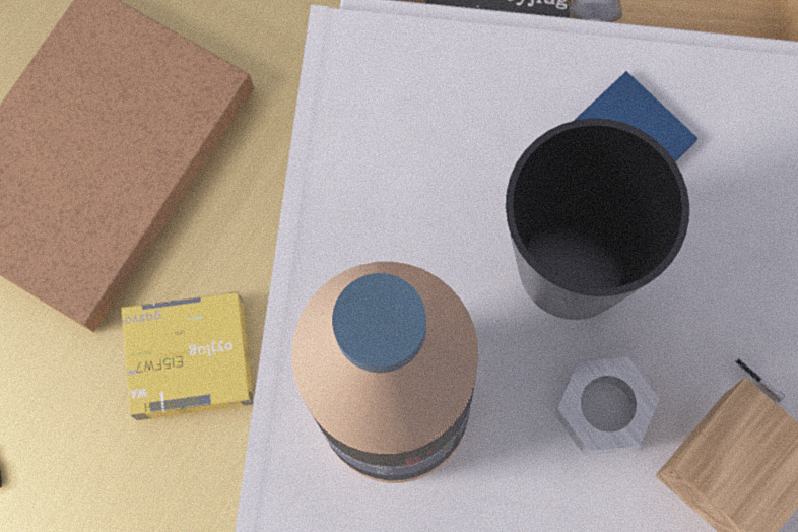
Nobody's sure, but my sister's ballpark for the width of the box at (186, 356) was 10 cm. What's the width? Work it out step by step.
Depth ≈ 112.3 cm
Edge pixels: (126, 364), (247, 347)
Span in the image = √((247 − 126)² + (364 − 347)²) = 122 px
Focal length ≈ 1550 px
Real span = depth × span in the image / focal length = 112.3 × 122 / 1550 = 8.8 cm
